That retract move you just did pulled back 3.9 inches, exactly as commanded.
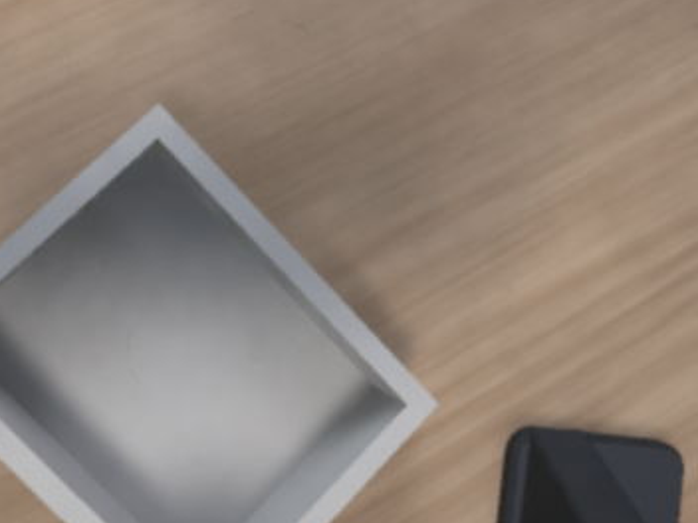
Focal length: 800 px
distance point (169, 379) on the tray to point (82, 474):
1.5 inches
